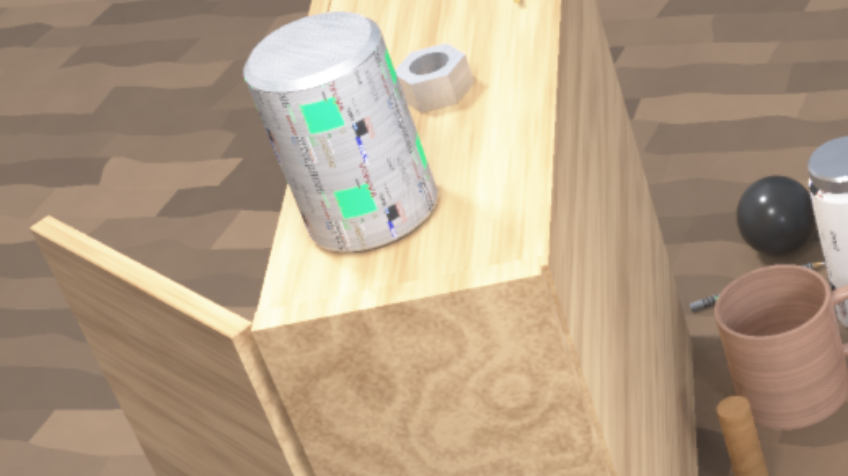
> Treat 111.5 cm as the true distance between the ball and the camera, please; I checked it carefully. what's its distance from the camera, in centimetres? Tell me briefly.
That's 111.5 cm.
